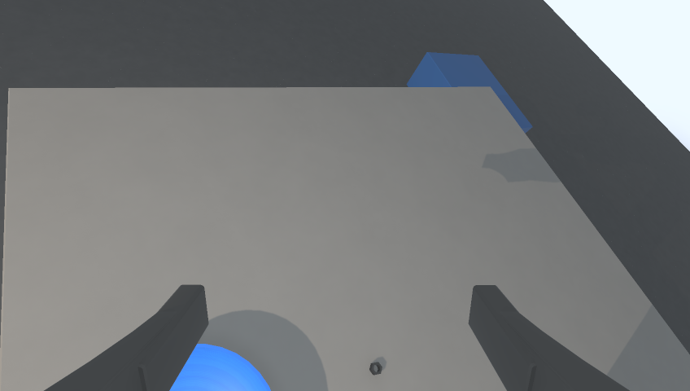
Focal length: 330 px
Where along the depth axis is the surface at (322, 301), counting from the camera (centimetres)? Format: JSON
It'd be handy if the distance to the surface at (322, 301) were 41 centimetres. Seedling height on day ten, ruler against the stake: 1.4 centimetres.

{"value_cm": 42}

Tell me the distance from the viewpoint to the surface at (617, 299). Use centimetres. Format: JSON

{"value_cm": 61}

